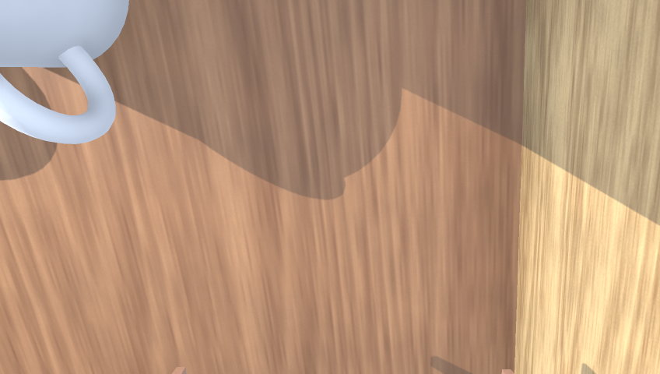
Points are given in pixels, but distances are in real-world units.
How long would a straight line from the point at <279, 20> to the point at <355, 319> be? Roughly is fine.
Close to 0.17m.

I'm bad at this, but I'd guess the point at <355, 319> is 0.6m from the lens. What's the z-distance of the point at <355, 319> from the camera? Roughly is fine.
Around 0.23m.

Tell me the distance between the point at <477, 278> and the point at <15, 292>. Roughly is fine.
That's roughly 0.26m.

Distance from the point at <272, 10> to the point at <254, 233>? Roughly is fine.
My estimate is 0.11m.

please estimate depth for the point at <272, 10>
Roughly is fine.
It's roughly 0.18m from the lens.

